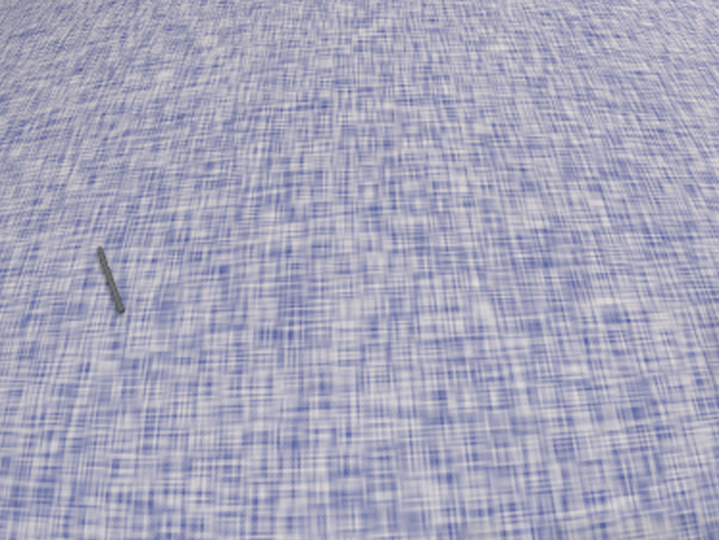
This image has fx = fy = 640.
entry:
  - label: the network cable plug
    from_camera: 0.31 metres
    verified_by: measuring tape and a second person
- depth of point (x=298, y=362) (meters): 0.314
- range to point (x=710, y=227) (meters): 0.358
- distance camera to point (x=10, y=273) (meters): 0.36
